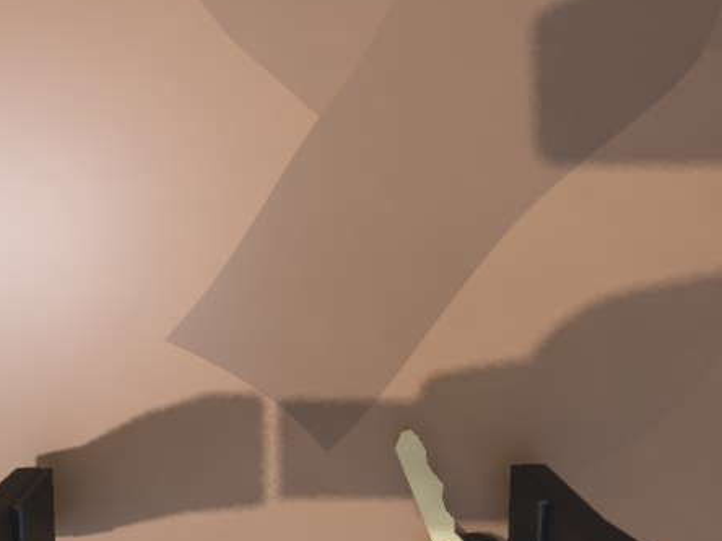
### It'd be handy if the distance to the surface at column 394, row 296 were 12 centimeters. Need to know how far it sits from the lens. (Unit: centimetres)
14

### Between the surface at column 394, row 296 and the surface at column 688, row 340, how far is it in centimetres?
7

